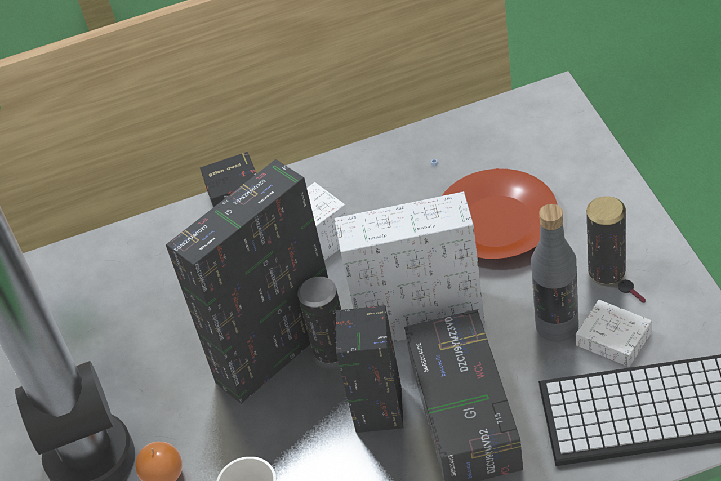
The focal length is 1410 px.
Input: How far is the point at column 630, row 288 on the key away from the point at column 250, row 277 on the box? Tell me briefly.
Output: Approximately 0.55 m.
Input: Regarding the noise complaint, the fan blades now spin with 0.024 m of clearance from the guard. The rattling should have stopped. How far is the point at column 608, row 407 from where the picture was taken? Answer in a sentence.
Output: That's 1.84 m.
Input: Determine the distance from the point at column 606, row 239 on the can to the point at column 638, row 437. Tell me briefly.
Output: Approximately 0.28 m.
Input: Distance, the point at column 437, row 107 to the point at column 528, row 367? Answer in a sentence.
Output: The distance is about 0.9 m.
